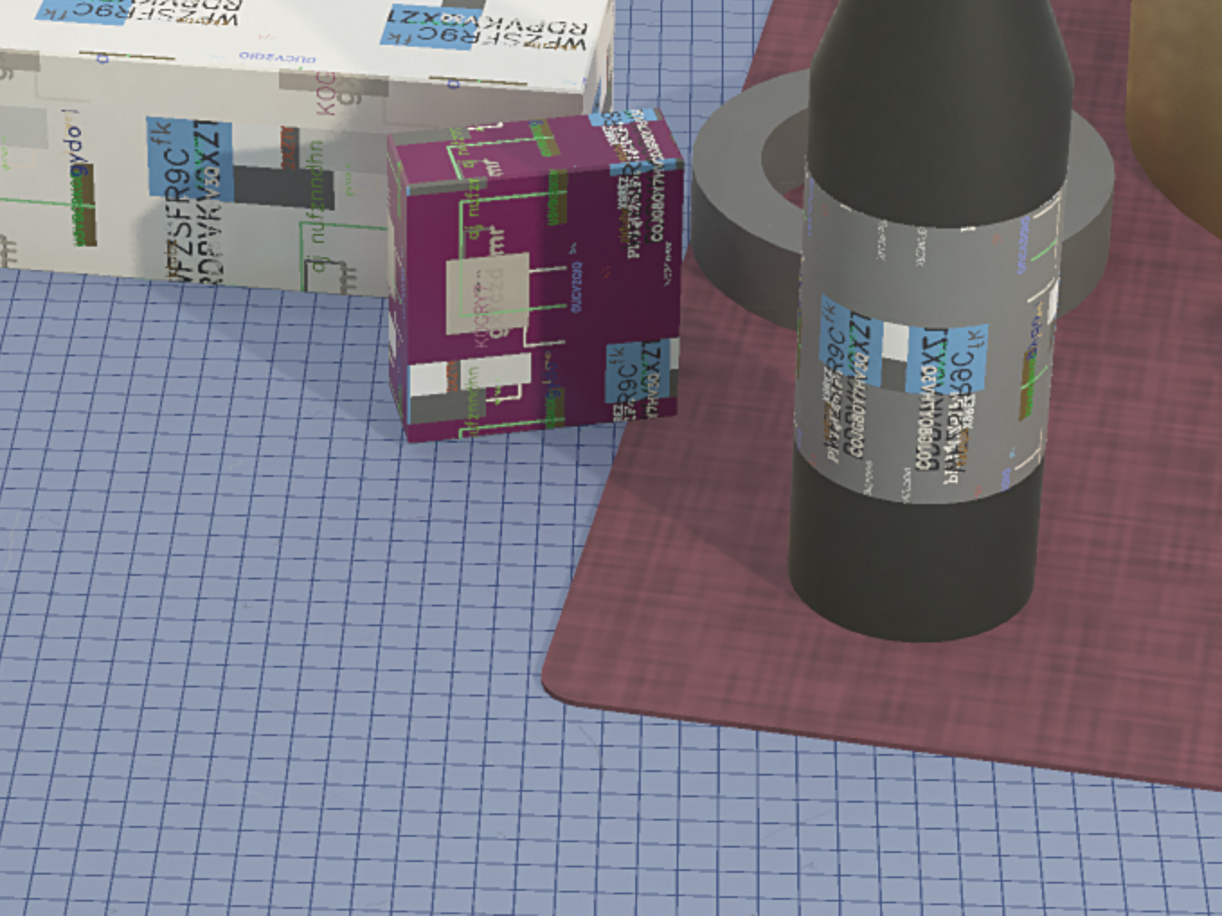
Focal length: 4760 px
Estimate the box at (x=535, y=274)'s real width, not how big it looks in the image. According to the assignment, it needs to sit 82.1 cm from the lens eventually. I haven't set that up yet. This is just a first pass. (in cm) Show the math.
Depth ≈ 119.3 cm
Edge pixels: (389, 289), (681, 261)
Size in pixels = √((681 - 389)² + (289 - 261)²) = 293 px
Physical size = depth × size in pixels / focal length = 119.3 × 293 / 4760 = 7.3 cm
